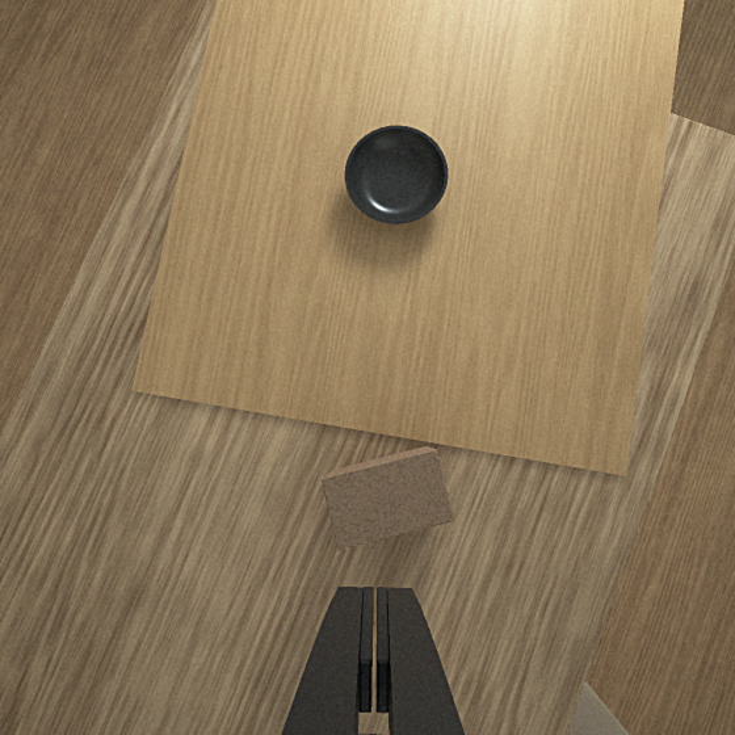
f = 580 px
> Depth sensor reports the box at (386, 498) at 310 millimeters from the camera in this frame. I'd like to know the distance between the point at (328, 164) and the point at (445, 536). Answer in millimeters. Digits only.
268
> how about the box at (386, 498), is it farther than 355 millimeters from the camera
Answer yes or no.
no
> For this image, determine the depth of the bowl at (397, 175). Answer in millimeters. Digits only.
407
